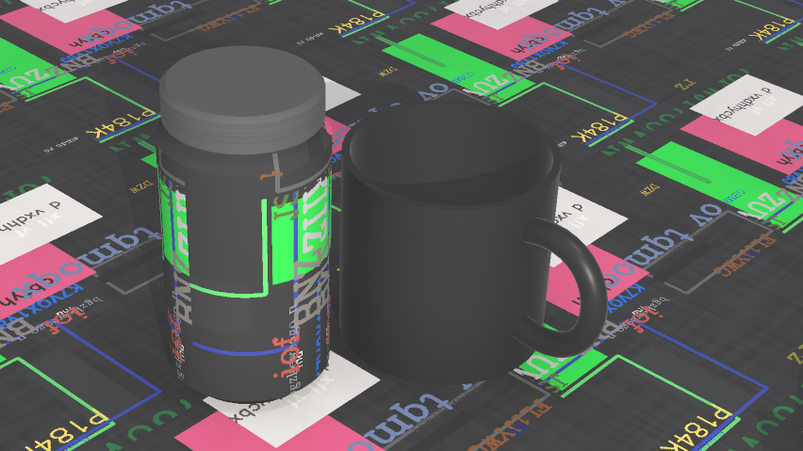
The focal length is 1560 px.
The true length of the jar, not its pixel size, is 5.1 inches.
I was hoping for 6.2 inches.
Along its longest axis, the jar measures 5.1 inches.
